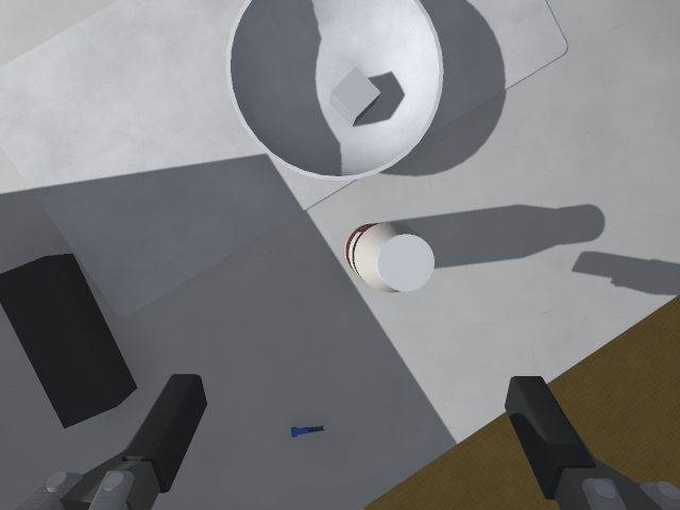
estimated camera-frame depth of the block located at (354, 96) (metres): 0.279
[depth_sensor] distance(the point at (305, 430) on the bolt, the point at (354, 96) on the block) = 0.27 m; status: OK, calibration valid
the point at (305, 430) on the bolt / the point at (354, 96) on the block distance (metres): 0.27
